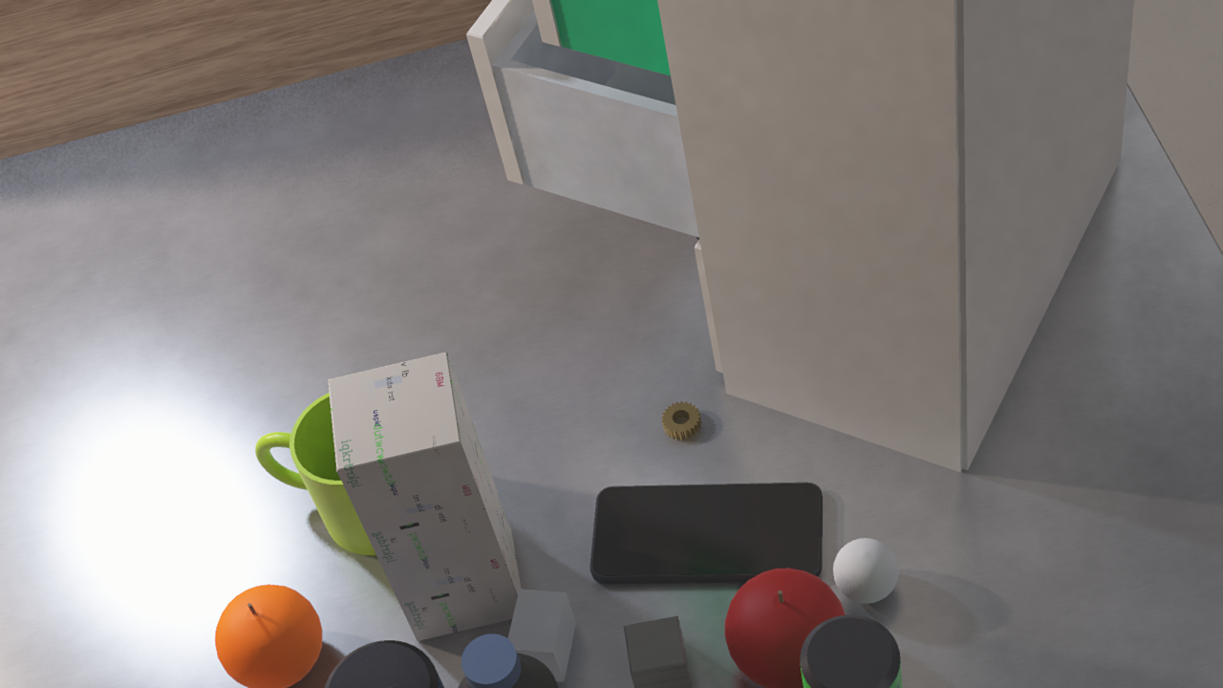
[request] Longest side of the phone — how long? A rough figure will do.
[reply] ~15 centimetres
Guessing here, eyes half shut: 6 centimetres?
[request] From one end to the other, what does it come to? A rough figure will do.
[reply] ~15 centimetres
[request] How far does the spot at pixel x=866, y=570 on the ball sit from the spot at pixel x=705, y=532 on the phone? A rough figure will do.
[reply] ~12 centimetres
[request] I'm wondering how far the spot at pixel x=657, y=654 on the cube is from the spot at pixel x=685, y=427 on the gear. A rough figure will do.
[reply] ~18 centimetres
